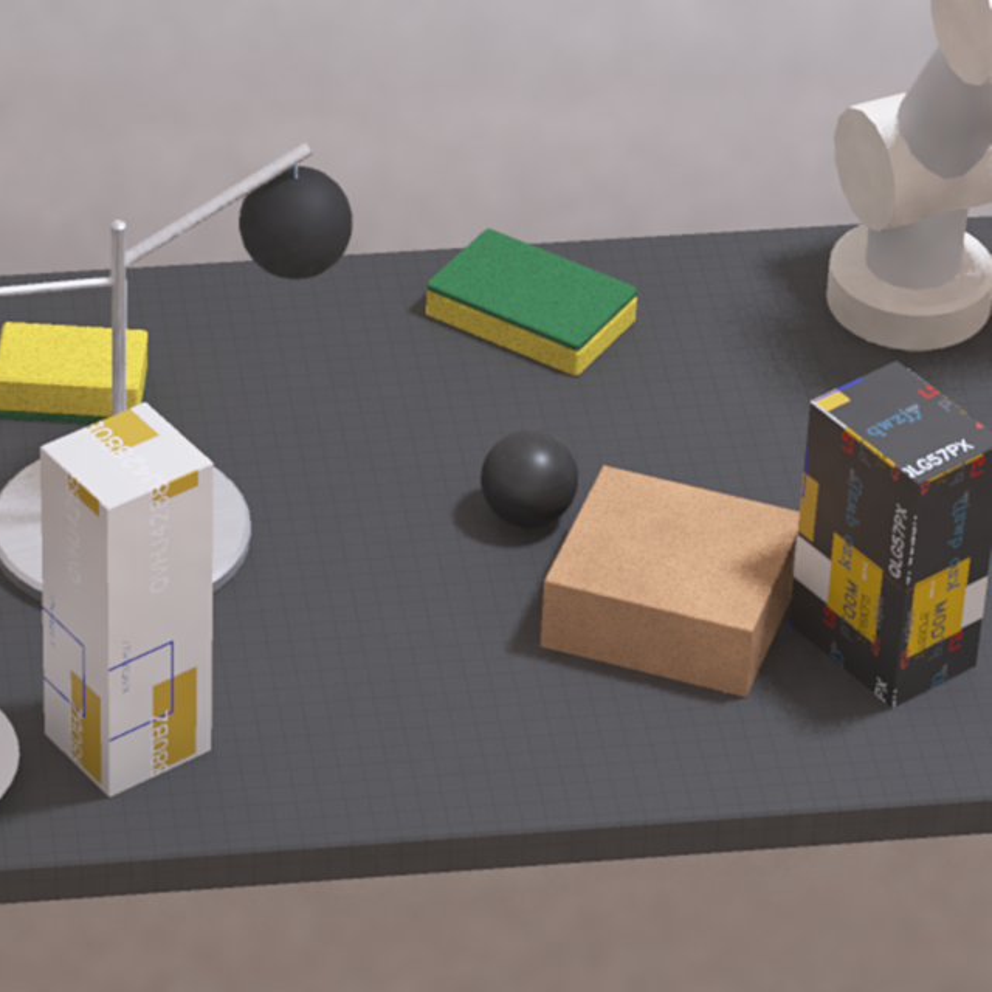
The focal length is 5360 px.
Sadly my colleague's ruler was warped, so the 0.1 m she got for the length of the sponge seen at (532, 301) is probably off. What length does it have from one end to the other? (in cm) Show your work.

Depth ~ 337.8 cm
Edge pixels: (444, 266), (617, 336)
Span in pixels = sqrt((617 - 444)**2 + (336 - 266)**2) = 187 px
Actual span = depth * span in pixels / focal length = 337.8 * 187 / 5360 = 11.8 cm
